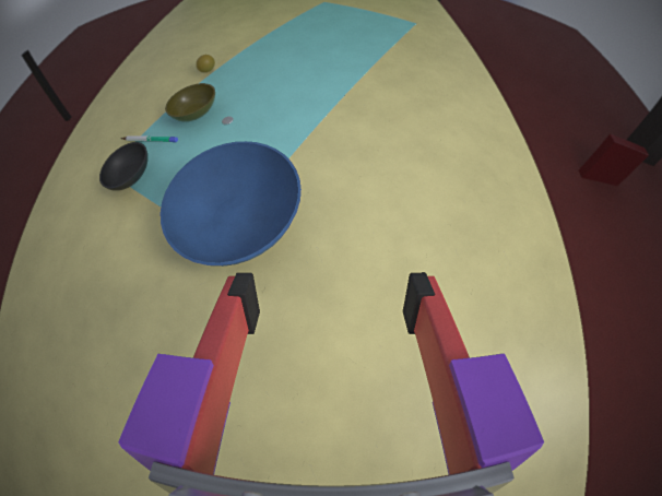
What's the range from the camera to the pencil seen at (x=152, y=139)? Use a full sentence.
The depth of the pencil seen at (x=152, y=139) is 39.1 centimetres.

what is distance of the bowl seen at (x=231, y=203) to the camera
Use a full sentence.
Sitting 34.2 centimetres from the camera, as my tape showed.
Along the camera's viewing axis, the bowl seen at (x=231, y=203) is 34.2 centimetres out.

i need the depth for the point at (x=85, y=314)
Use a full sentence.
In camera coordinates, the point at (x=85, y=314) has a depth of 28.3 centimetres.

